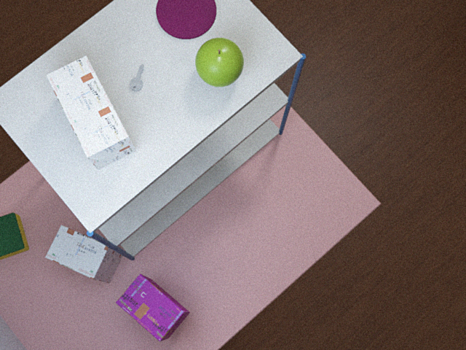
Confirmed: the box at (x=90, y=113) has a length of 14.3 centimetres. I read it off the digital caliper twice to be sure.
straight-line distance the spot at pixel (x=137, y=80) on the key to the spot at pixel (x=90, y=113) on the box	11.1 centimetres
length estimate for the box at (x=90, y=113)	14.3 centimetres
